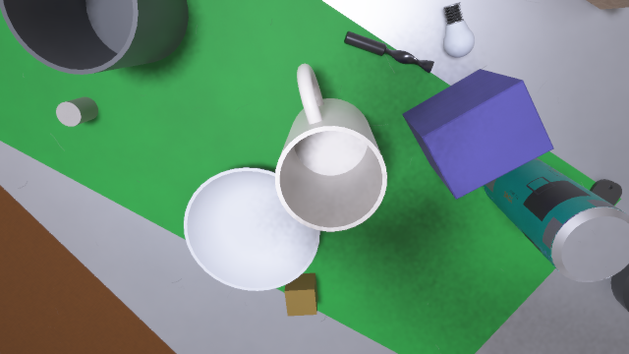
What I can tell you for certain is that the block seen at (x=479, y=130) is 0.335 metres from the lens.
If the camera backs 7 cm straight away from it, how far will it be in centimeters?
40.5
